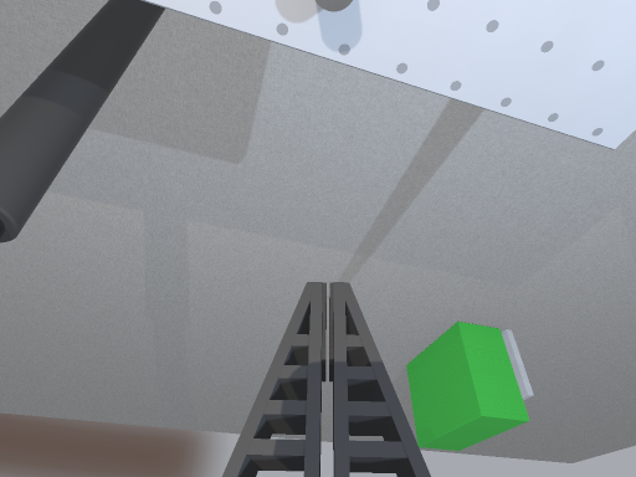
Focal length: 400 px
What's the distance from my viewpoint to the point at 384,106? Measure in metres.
The point at 384,106 sits 1.26 meters from the camera.
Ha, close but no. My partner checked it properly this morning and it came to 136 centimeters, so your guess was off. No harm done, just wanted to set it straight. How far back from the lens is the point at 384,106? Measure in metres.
The range from the camera to the point at 384,106 is 1.36 meters.
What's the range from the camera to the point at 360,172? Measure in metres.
The depth at the point at 360,172 is 1.58 meters.
